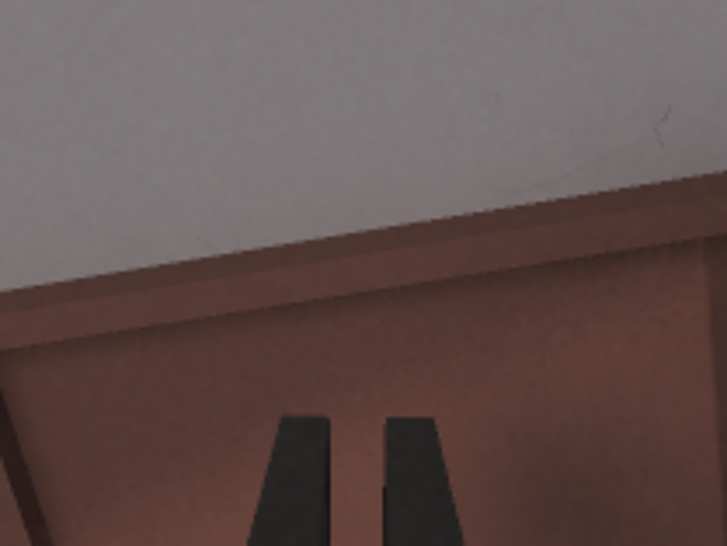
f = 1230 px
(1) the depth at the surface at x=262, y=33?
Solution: Around 19 cm.
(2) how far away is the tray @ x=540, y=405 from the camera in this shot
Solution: It's about 20 cm away.
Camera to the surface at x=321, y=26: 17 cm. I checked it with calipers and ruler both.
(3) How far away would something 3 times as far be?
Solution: It works out to 51 cm.
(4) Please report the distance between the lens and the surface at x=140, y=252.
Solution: 18 cm.
